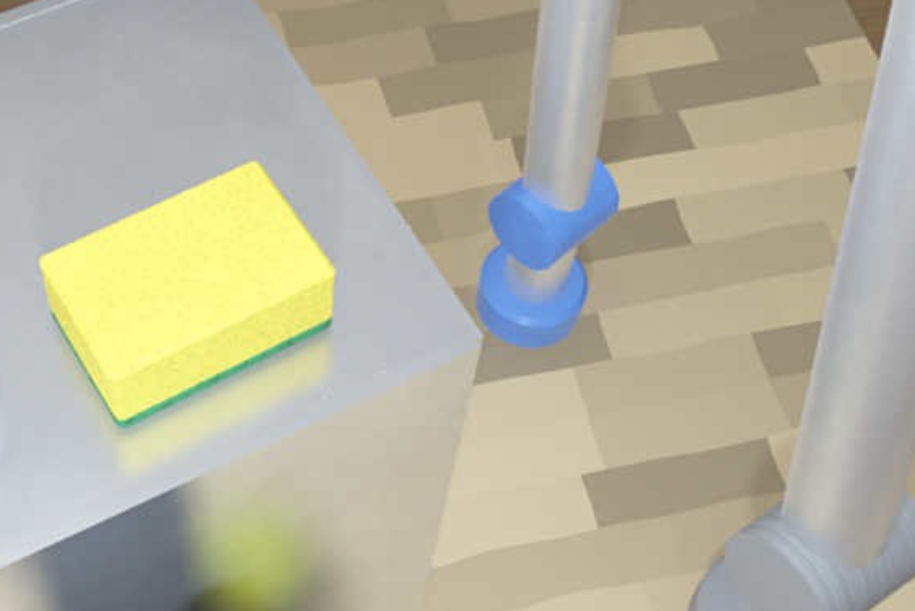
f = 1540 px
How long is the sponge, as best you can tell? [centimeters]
About 10.2 cm.

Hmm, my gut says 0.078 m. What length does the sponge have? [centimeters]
About 10.2 cm.

